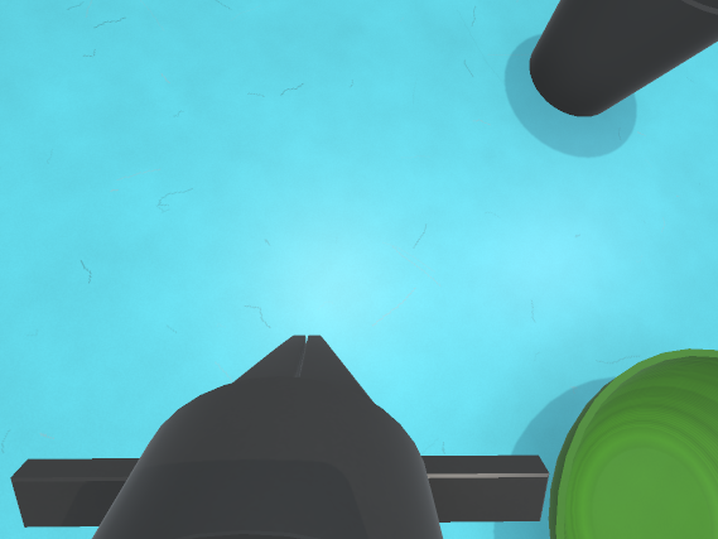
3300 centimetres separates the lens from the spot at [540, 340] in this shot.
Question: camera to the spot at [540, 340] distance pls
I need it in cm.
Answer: About 22 centimetres, going by the photo. Is 3300 centimetres a typo?

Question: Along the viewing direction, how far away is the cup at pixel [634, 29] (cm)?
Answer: The camera is 20 centimetres from the cup at pixel [634, 29].

